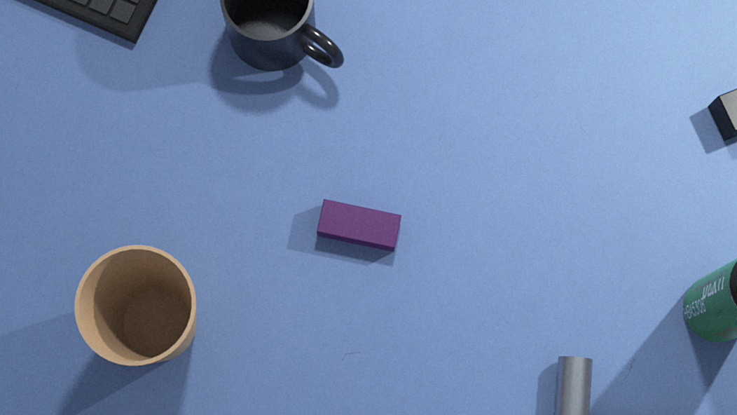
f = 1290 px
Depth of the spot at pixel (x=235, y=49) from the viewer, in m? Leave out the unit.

1.046

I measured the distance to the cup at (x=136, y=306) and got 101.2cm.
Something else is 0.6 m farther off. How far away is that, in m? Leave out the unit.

1.612

